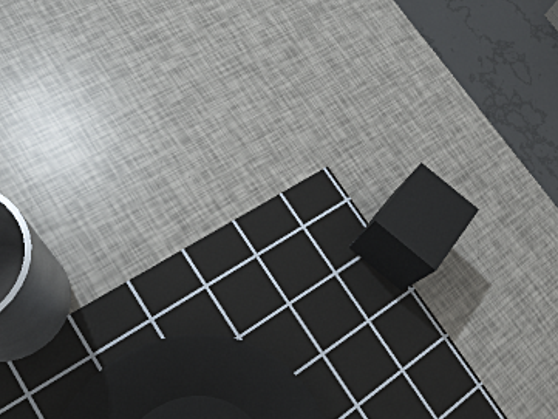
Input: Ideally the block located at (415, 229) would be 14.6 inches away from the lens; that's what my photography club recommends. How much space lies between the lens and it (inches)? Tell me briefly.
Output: Roughly 14.7 inches from the viewpoint.
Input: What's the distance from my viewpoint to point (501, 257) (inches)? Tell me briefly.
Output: I'd say 17.7 inches.
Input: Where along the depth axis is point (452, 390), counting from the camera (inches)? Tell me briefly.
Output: Approximately 15.9 inches.
